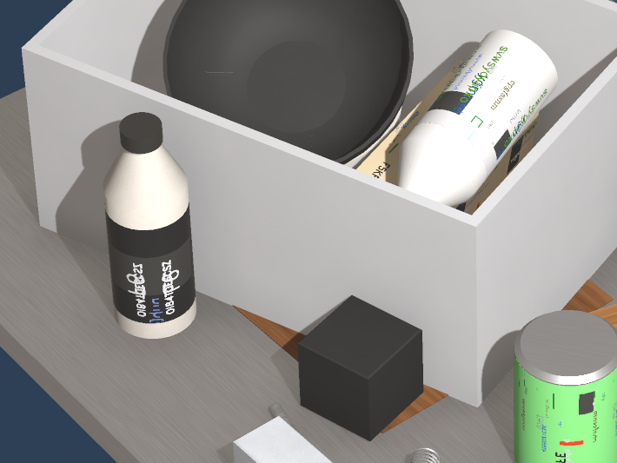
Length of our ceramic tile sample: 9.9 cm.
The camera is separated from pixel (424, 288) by 281 cm.
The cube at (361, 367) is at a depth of 280 cm.
